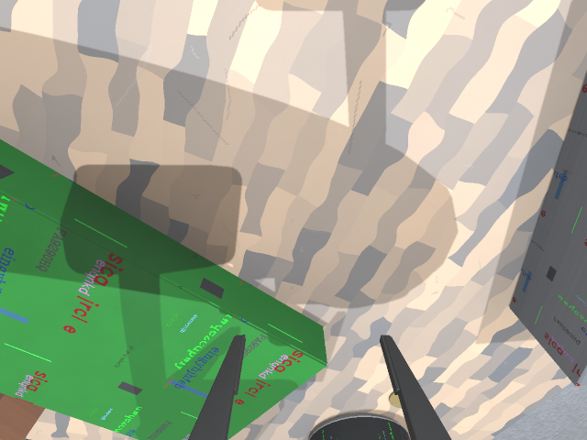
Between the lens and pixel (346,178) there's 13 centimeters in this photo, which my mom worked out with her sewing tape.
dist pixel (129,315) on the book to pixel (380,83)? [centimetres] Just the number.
14

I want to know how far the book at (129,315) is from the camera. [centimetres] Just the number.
13.4

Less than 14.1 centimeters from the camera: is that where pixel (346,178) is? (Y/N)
Y

